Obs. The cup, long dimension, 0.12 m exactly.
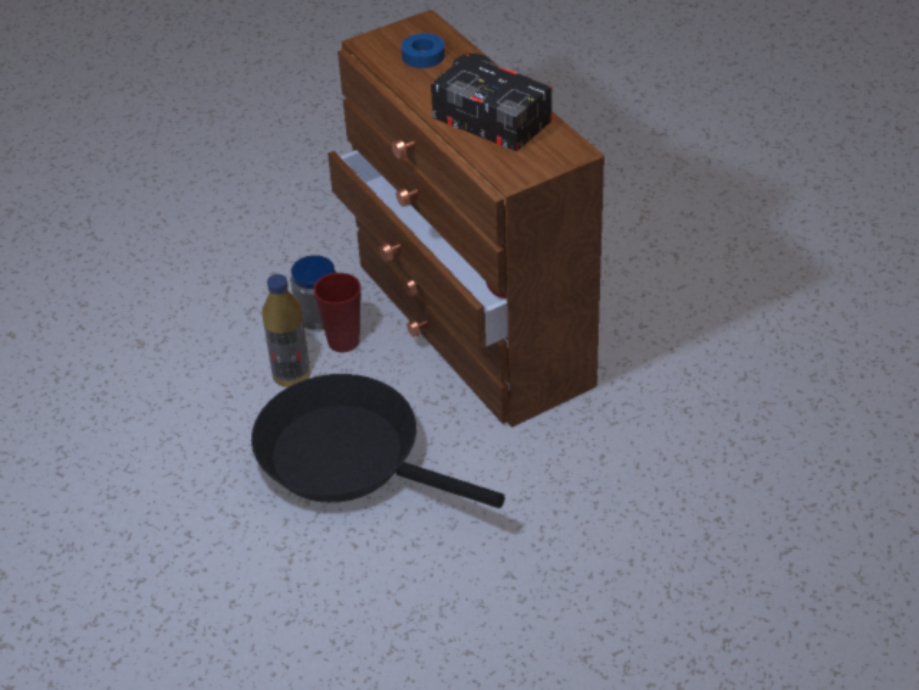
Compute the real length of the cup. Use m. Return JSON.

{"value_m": 0.12}

